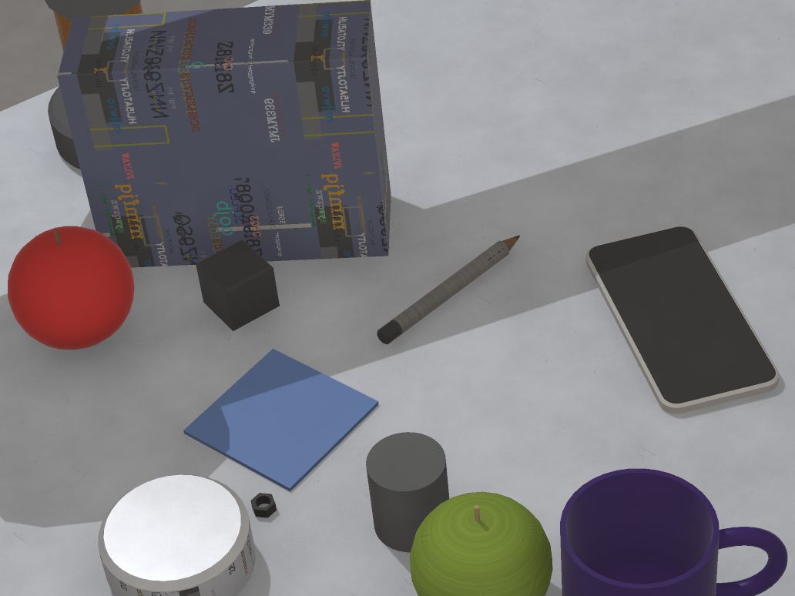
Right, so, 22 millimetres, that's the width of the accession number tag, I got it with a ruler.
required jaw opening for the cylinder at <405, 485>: 43 millimetres
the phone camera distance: 1165 millimetres
